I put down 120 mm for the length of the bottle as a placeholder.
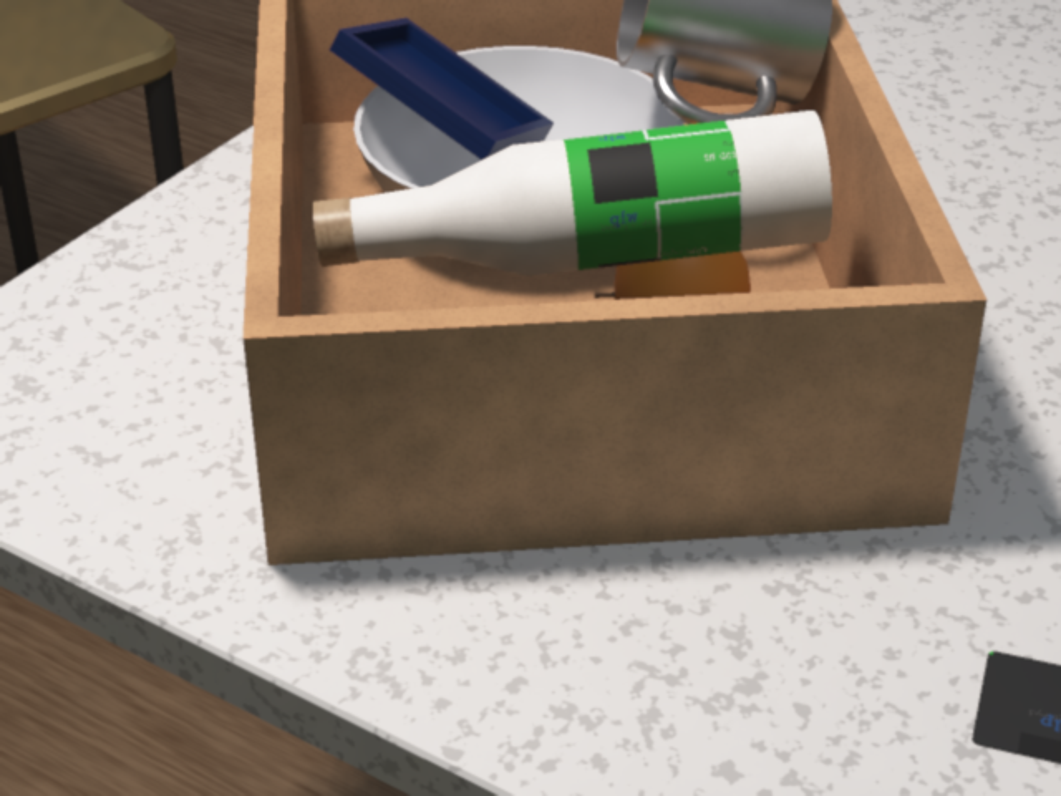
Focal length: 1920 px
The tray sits 1046 mm from the camera.
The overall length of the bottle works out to 231 mm.
